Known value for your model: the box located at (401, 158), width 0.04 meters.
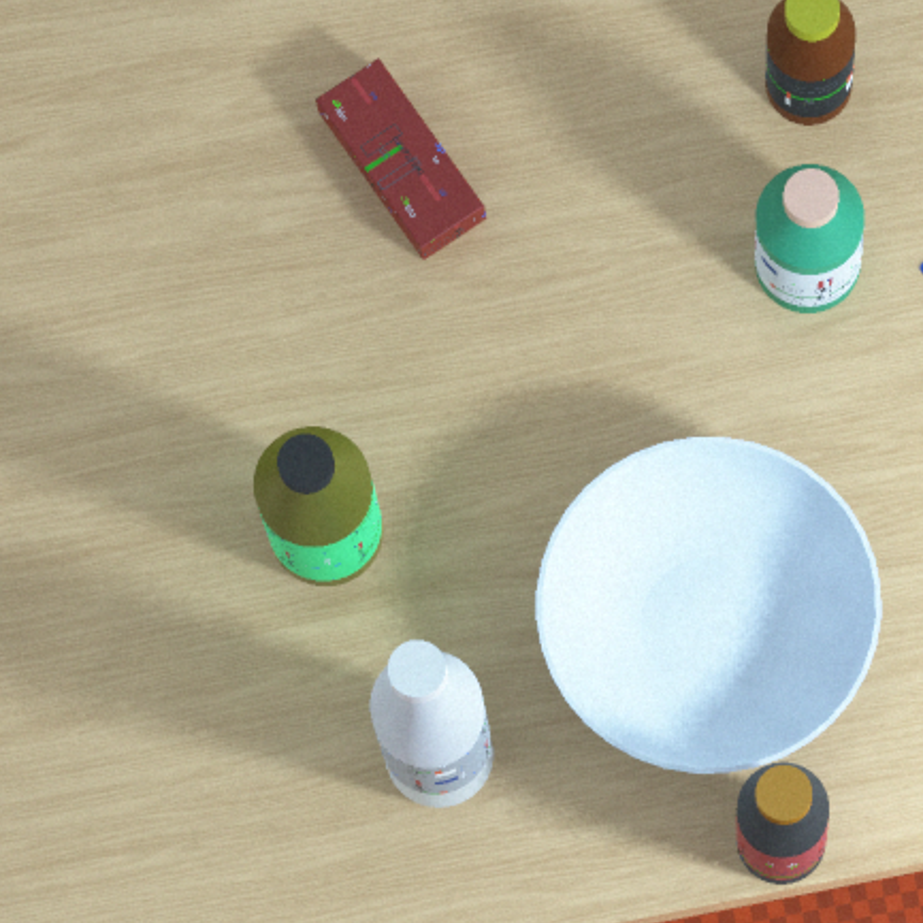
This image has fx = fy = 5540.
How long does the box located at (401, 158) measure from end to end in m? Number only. 0.1
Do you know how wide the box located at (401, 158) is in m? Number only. 0.04
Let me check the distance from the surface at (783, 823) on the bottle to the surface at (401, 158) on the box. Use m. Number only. 0.42
